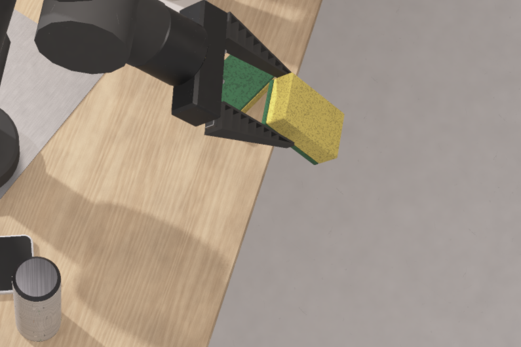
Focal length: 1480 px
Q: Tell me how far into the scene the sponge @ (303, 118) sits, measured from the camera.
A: 156 cm
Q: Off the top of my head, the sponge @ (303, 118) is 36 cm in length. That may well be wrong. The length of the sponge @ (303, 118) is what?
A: 10 cm
